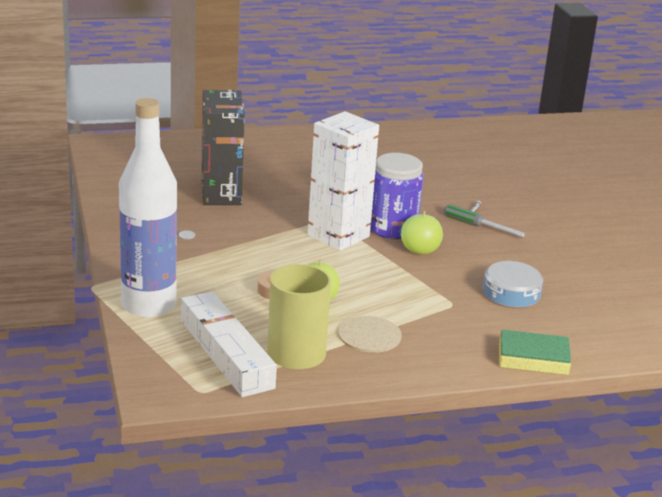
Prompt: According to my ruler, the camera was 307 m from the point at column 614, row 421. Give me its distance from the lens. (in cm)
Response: About 307 cm, going by the photo. Is 307 m a typo?

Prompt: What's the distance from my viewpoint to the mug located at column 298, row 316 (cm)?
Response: 161 cm

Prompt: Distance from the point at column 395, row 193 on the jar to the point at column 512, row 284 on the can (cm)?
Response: 25 cm

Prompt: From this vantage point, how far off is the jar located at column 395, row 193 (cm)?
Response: 194 cm

